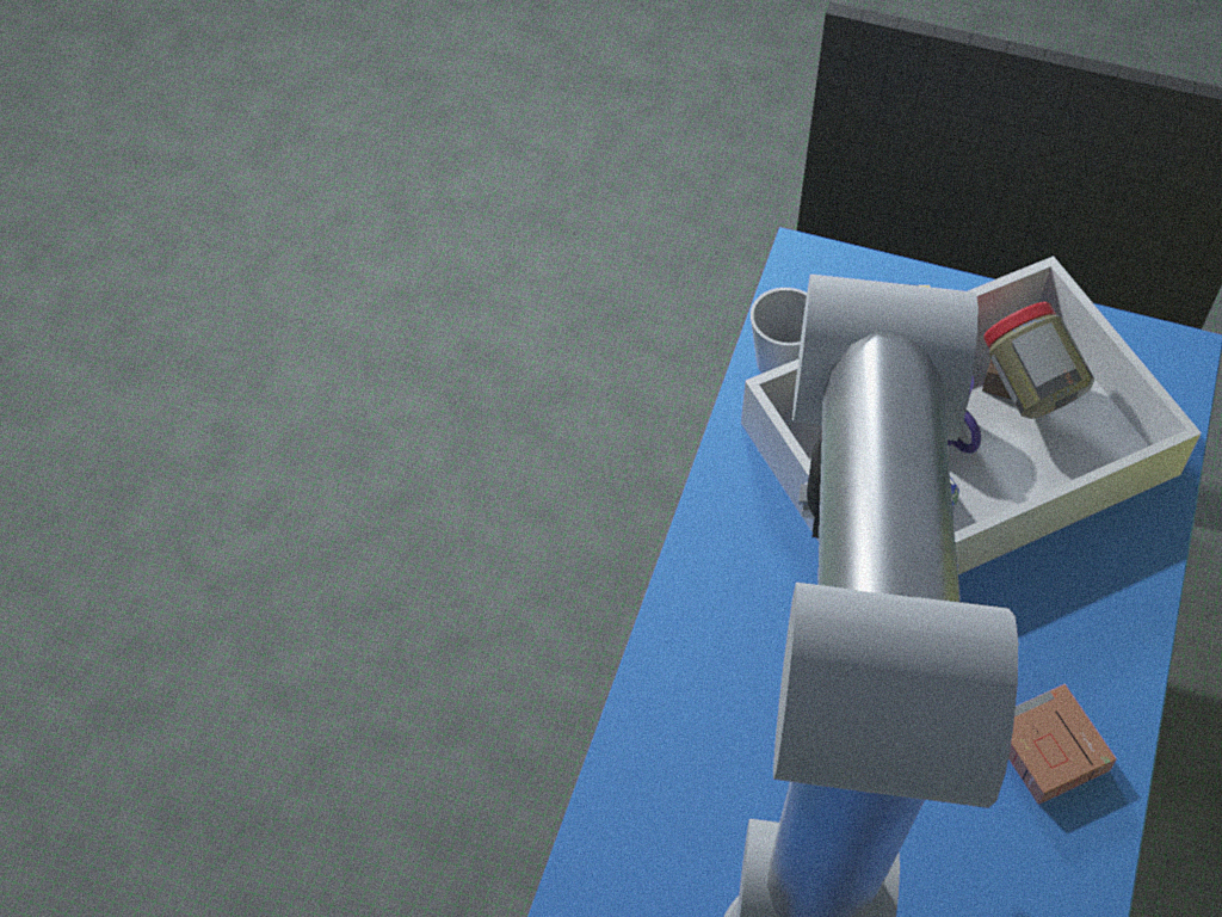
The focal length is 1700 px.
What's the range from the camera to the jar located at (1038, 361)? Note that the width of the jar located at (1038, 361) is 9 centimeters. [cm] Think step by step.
Real span ≈ 9.0 cm (from the question)
Edge pixels: (1001, 379), (1073, 341)
Span in the image = √((1073 − 1001)² + (379 − 341)²) = 81 px
Depth = focal length × real span ÷ span in the image = 1700 × 9.0 ÷ 81 = 188.9 cm
